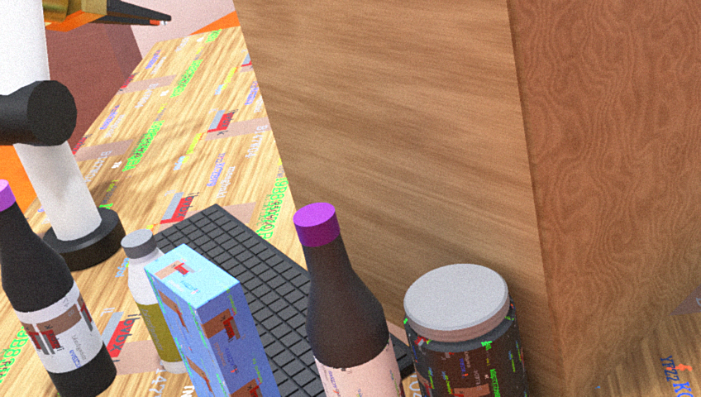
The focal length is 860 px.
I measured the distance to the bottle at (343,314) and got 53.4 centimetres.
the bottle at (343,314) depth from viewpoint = 53.4 centimetres.
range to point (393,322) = 73.1 centimetres.
